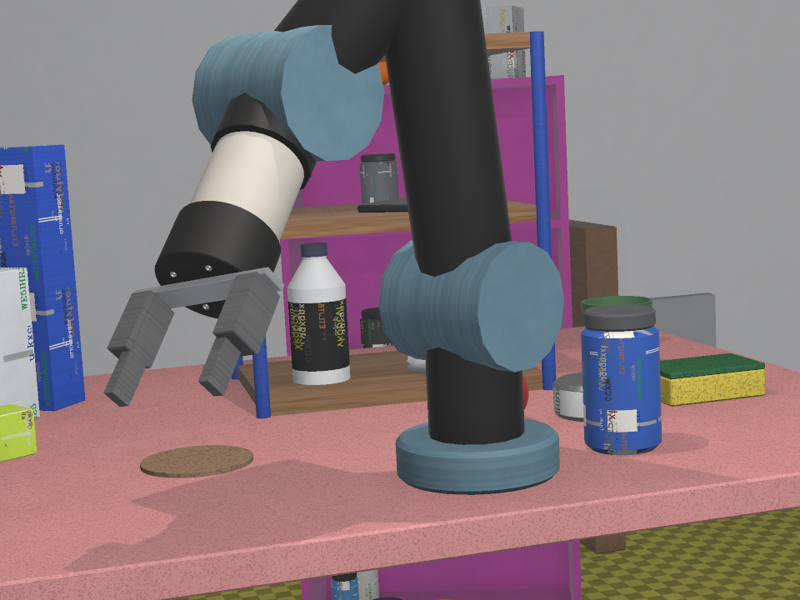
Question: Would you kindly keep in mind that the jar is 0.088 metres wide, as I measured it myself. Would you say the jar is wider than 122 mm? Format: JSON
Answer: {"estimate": false}

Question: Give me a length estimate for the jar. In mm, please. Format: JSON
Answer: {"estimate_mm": 173}

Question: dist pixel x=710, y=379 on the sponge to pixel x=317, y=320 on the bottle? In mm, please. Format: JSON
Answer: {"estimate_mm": 558}

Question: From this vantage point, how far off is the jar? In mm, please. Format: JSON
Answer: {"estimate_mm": 1580}

